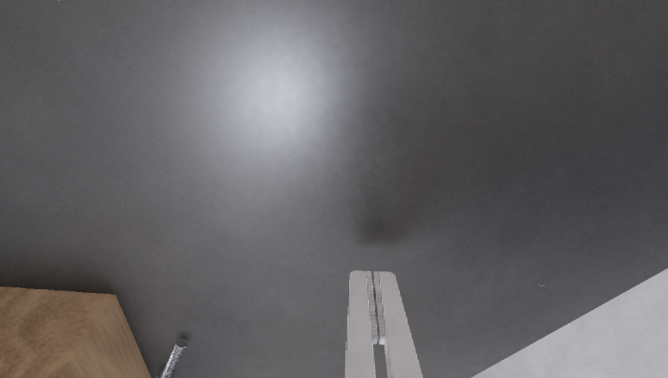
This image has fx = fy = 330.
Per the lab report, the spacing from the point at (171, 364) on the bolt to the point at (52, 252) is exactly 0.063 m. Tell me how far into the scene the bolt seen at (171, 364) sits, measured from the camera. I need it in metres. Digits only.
0.133
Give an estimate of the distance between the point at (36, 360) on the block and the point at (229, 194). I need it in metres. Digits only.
0.076
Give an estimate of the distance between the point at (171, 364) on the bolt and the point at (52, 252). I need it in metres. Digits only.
0.063
